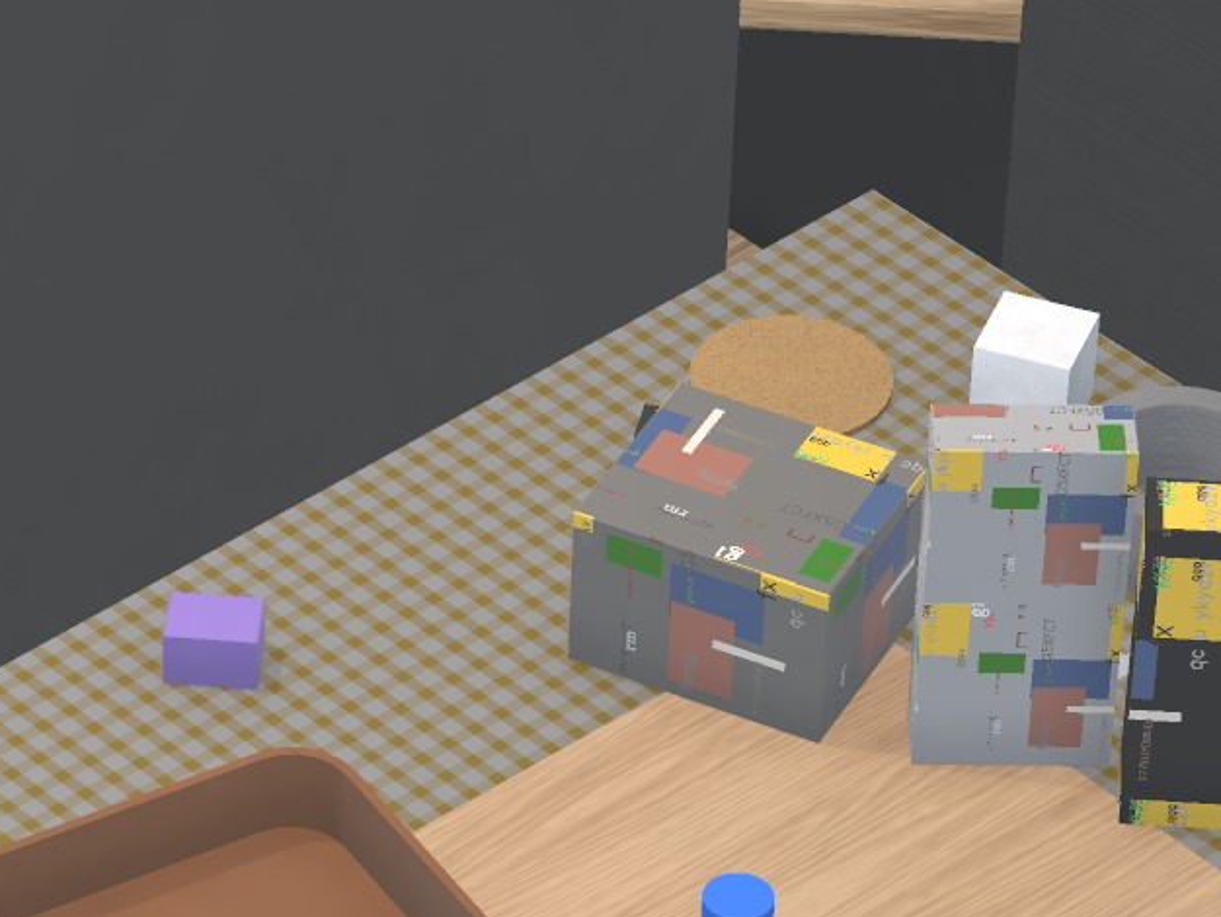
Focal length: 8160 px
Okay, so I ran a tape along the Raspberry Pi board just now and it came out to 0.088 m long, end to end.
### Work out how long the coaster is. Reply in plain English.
Roughly 0.09 m.

